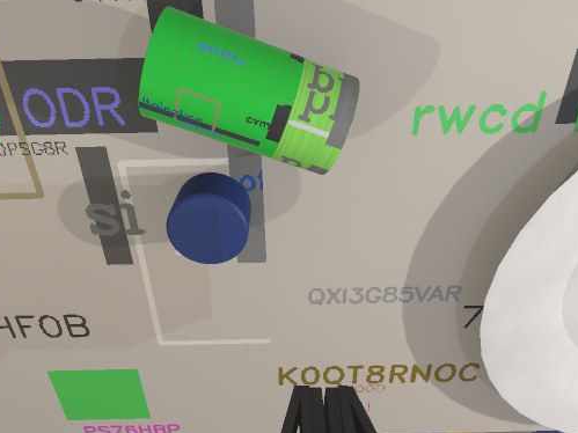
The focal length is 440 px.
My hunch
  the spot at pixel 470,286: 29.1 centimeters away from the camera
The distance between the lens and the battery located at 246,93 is 12.5 centimeters.
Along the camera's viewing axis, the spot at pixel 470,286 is 20.1 centimeters out.
